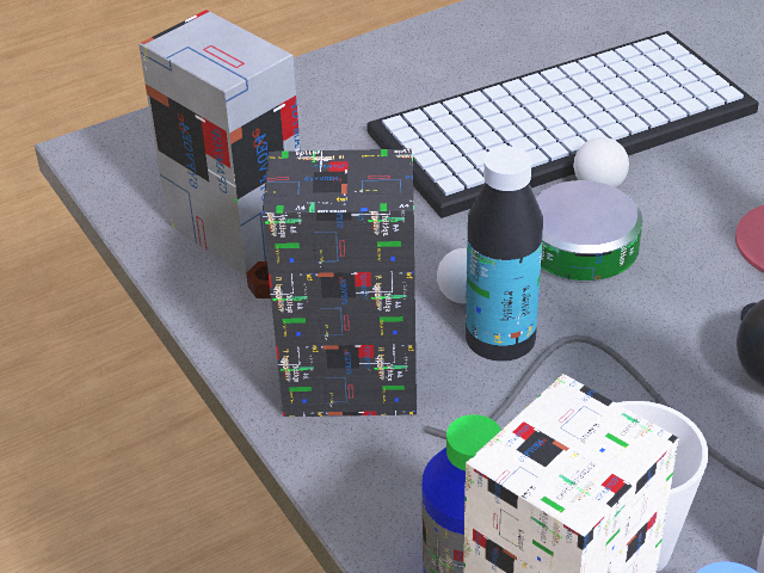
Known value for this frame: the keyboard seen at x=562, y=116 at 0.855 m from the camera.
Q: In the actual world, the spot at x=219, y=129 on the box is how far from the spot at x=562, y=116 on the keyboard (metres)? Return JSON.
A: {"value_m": 0.24}
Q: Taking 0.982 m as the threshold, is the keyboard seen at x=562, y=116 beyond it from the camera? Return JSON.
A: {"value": false}
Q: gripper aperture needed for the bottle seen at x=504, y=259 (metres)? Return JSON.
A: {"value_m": 0.035}
